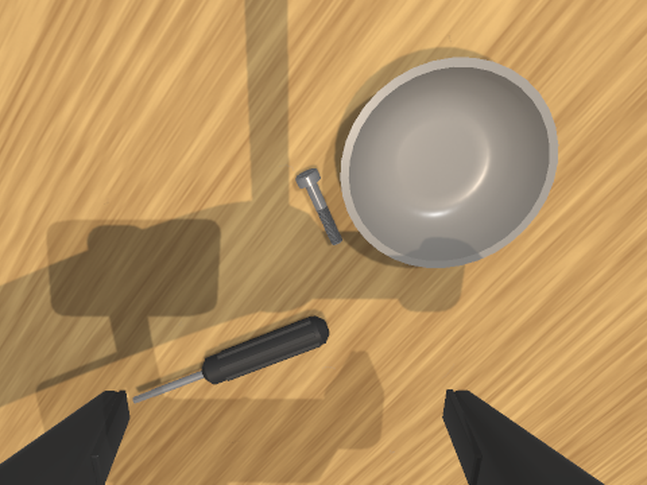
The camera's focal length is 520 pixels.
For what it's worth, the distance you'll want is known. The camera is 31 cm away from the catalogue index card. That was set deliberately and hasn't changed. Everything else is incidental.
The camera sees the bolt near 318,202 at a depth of 20.5 cm.
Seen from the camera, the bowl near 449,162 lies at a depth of 20.5 cm.
